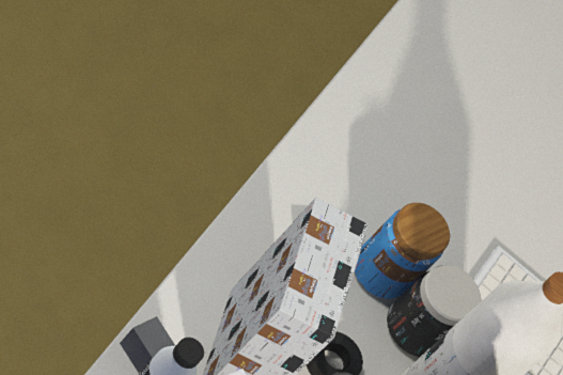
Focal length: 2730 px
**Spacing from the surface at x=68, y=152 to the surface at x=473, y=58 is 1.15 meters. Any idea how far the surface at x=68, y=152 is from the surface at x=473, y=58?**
1.15 meters

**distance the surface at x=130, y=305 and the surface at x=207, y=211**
0.27 meters

